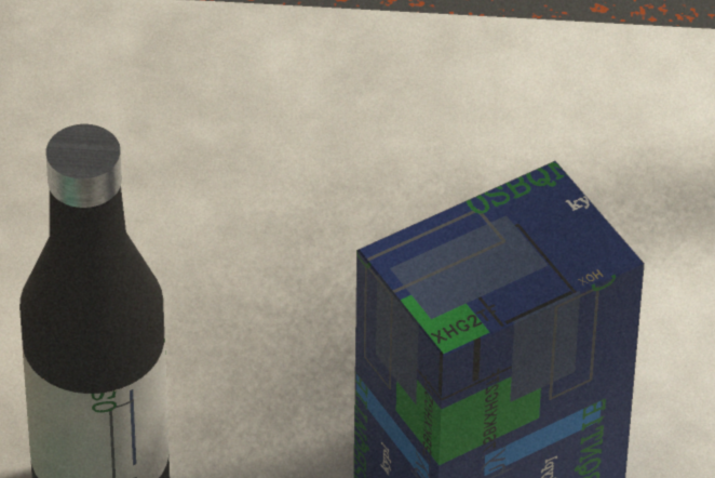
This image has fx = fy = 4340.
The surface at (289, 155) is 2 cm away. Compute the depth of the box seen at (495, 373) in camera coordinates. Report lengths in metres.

1.79 m

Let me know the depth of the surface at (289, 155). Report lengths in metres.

2 cm can't be right. It looks like about 2.05 m.

